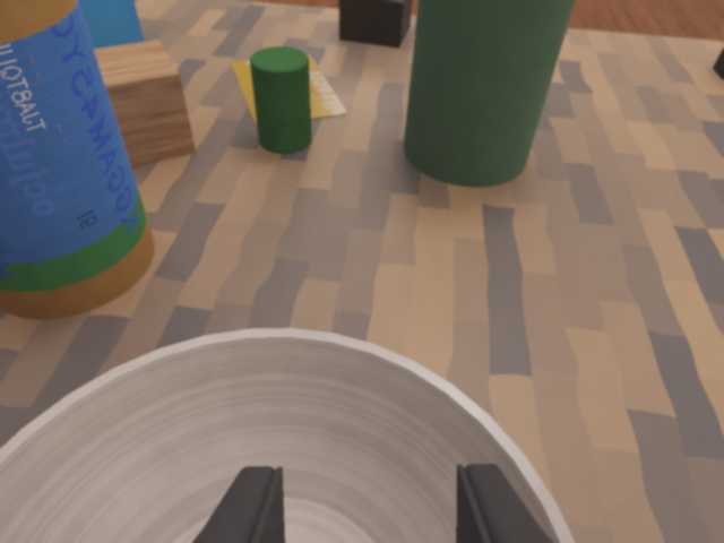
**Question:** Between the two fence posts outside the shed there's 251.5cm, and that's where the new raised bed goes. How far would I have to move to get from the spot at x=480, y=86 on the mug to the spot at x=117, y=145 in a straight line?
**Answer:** 14.7cm

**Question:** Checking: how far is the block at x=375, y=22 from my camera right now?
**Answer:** 37.3cm

